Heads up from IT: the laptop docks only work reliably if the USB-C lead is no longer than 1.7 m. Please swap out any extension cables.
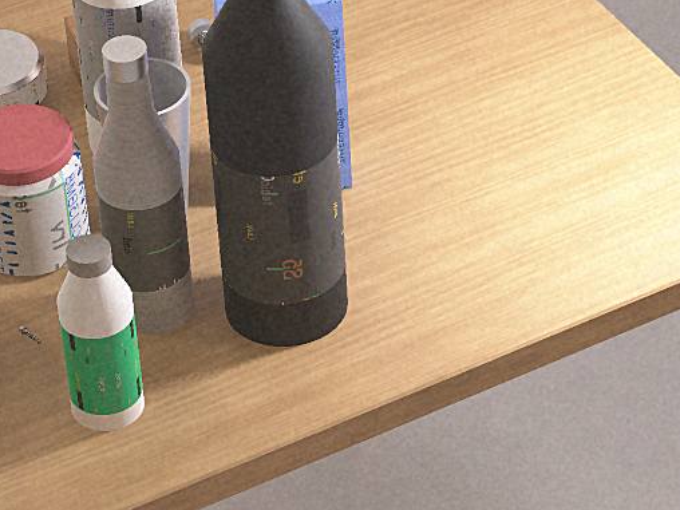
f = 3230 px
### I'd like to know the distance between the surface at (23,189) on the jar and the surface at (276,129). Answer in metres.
0.23 m.

